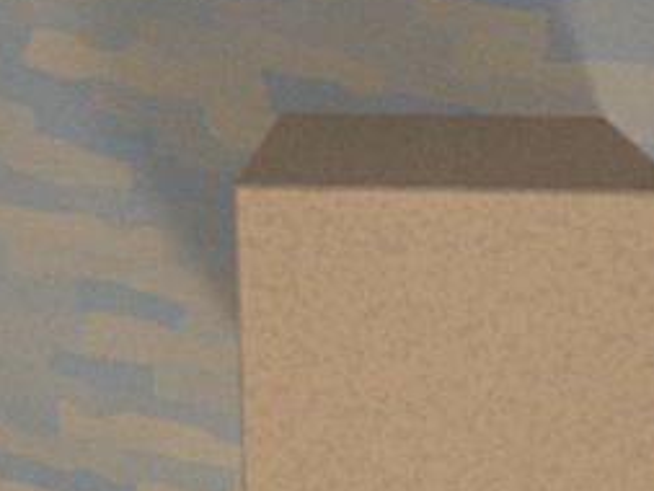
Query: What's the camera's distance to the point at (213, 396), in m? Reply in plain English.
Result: That's 0.288 m.
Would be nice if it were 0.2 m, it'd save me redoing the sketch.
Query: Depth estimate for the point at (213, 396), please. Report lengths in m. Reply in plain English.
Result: It's 0.288 m away.
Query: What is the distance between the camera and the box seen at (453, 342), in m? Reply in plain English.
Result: Somewhere near 0.192 m.
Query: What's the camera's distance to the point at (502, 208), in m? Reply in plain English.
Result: 0.184 m or so.
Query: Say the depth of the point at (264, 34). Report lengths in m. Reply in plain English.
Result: I'd estimate 0.257 m.
